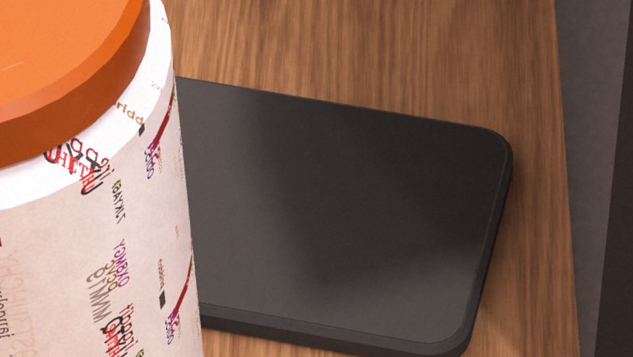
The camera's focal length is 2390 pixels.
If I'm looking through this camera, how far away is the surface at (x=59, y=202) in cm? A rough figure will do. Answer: approx. 42 cm
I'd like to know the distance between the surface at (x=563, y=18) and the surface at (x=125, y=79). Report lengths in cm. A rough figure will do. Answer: approx. 20 cm
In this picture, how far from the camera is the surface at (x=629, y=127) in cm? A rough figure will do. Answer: approx. 45 cm
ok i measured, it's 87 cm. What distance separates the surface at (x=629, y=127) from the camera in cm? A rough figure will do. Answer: 87 cm
